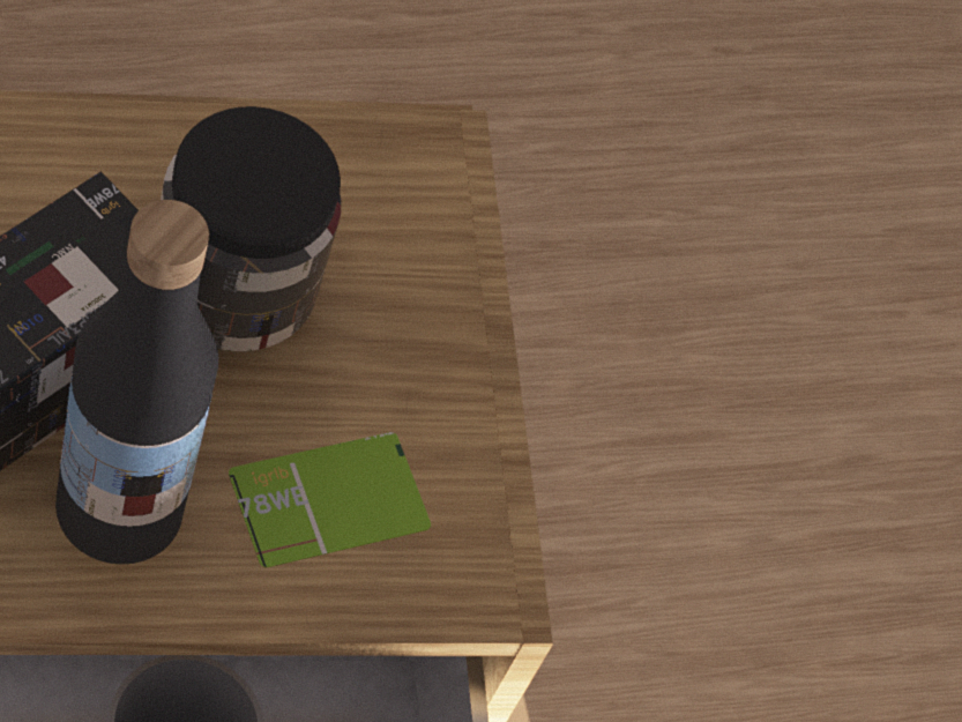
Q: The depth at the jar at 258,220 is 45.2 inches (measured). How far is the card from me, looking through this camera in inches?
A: The z-distance from the camera to the card is 47.1 inches.
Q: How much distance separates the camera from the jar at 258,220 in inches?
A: The jar at 258,220 has a depth from the camera of 45.2 inches.
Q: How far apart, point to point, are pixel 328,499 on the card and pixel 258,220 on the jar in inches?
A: As the crow flies, pixel 328,499 on the card to pixel 258,220 on the jar is 5.8 inches.
